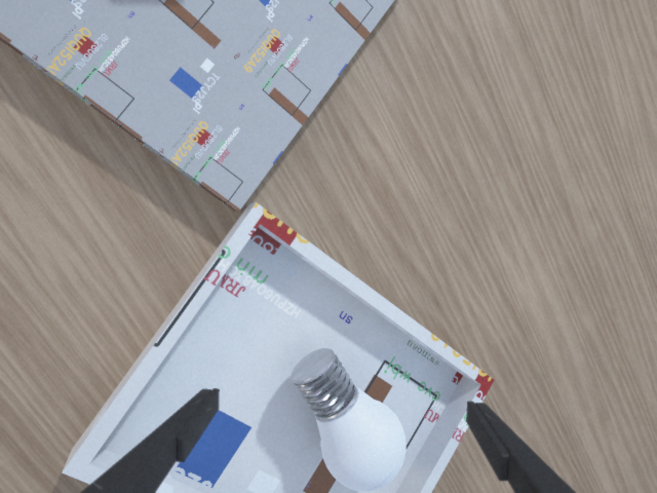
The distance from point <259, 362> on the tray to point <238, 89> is 139mm.
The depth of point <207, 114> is 194mm.
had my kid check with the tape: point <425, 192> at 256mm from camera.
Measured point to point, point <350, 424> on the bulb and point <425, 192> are 141mm apart.
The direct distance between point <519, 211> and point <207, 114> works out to 211mm.
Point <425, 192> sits 256mm from the camera.
